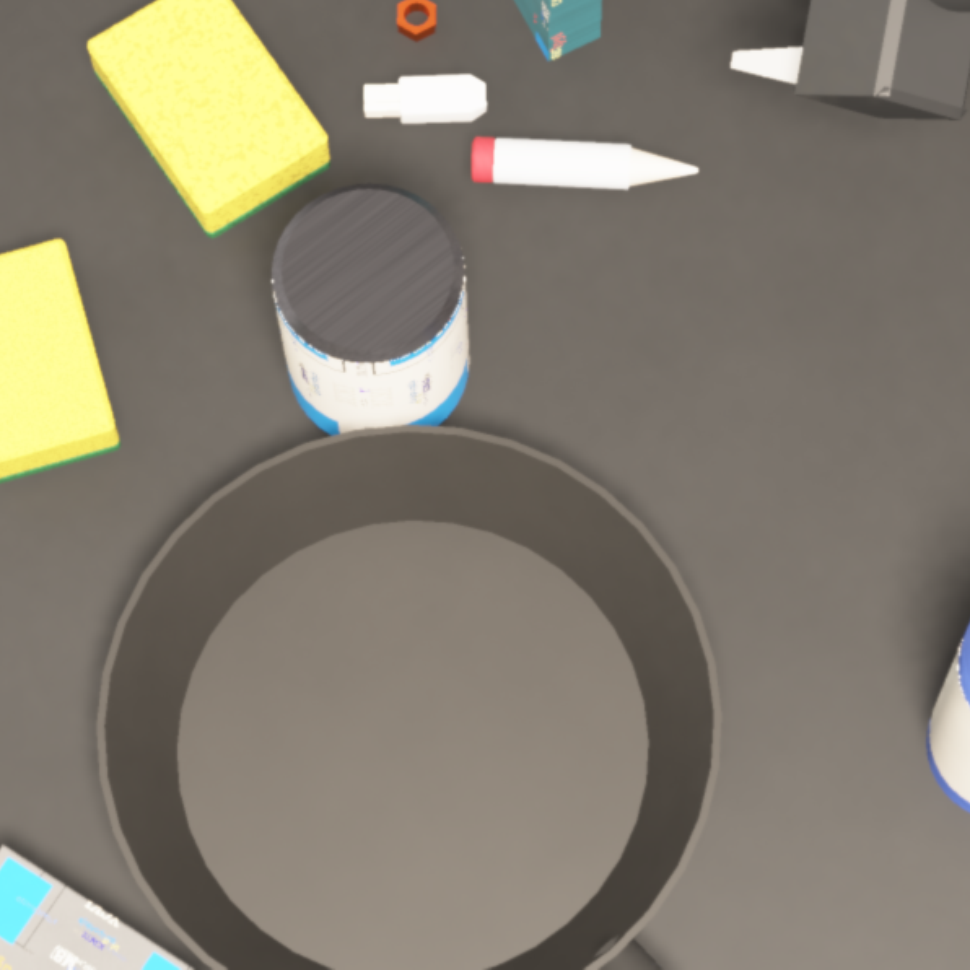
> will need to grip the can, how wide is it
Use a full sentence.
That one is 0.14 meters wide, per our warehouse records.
The physical width of the can comes out to 0.14 meters.
